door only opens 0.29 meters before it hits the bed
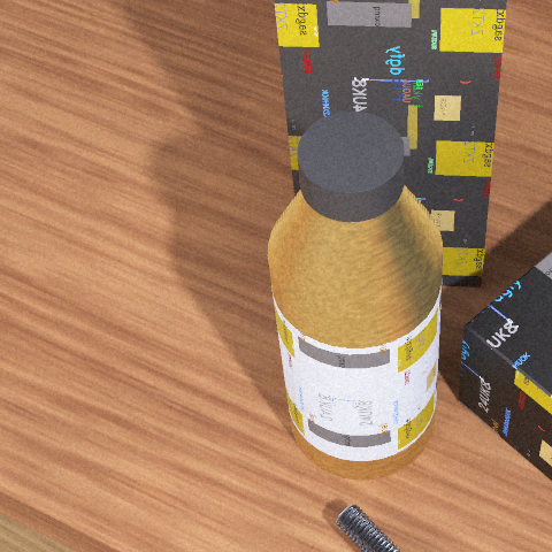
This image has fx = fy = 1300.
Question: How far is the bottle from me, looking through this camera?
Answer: 0.382 meters.

